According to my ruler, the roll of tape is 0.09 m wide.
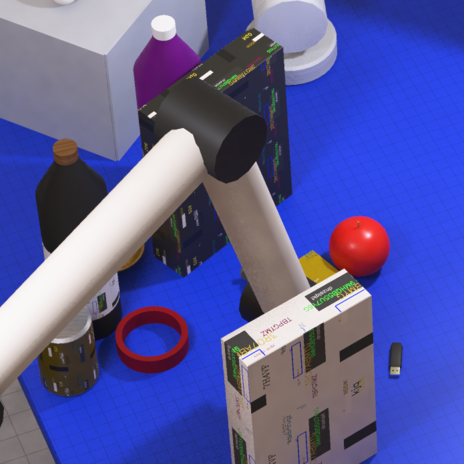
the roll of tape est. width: 0.09 m
